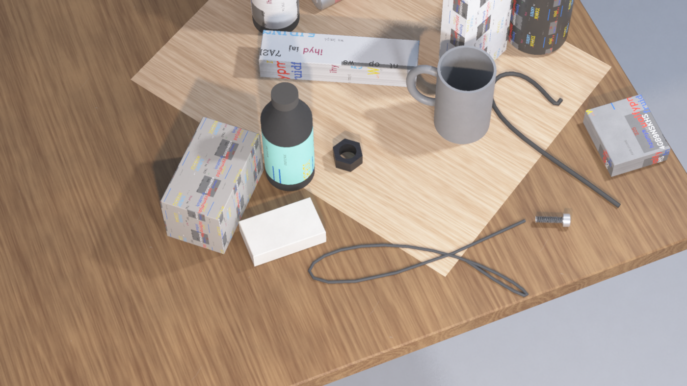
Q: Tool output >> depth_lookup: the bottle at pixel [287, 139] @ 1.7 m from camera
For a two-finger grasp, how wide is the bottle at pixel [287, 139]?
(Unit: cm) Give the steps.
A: Depth: about 170.0 cm (as stated)
Opposite edges: (262, 138), (313, 135)
Span in the image = sqrt((313 - 262)^2 + (138 - 135)^2) = 51 px
Focal length: about 1540 px
Physical span = depth * span in the image / focal length = 170.0 * 51 / 1540 = 5.6 cm
